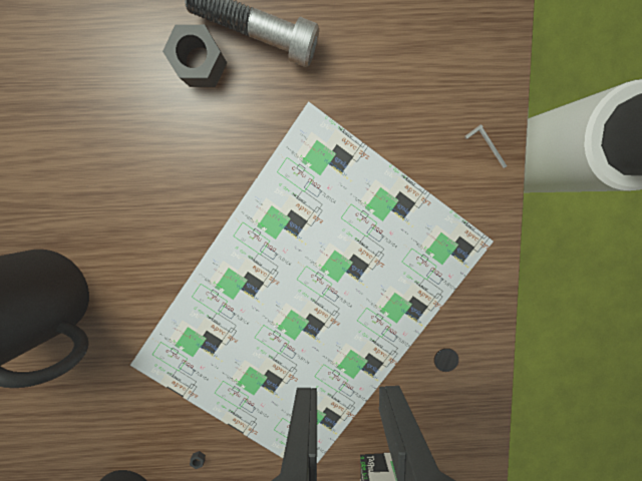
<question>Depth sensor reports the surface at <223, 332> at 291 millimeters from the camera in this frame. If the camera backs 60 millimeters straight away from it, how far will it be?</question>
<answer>That would be 351 millimeters.</answer>
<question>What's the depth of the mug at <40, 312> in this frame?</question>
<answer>233 millimeters.</answer>
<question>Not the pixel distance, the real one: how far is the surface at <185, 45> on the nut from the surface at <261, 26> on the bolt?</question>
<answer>It comes to 66 millimeters.</answer>
